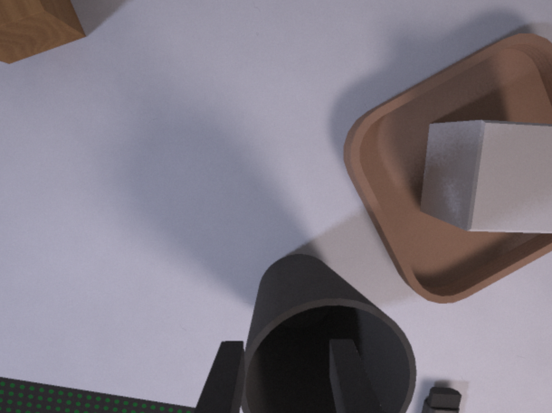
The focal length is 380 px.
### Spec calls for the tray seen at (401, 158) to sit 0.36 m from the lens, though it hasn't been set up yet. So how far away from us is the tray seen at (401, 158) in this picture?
0.247 m.

